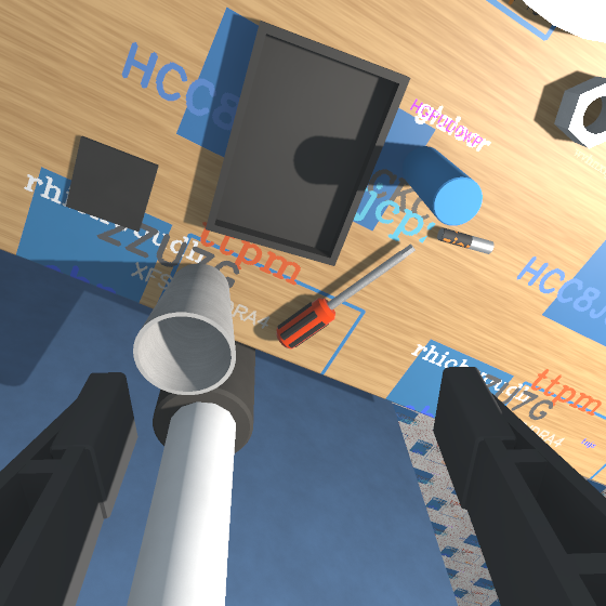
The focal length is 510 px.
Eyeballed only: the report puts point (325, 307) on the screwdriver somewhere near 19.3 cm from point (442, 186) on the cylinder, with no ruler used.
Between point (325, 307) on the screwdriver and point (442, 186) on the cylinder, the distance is 14.4 cm.
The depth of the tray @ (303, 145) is 36.1 cm.
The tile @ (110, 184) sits 36.5 cm from the camera.
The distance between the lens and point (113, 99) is 34.1 cm.
